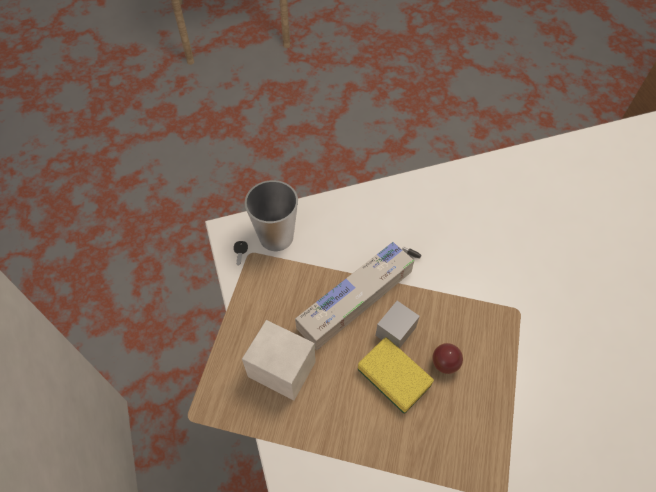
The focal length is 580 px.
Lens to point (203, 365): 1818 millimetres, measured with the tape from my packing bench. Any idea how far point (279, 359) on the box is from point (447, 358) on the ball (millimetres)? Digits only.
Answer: 268
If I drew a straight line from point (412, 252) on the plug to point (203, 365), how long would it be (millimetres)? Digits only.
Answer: 997
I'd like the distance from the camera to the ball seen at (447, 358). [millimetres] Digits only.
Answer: 920
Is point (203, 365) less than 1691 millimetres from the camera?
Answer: No
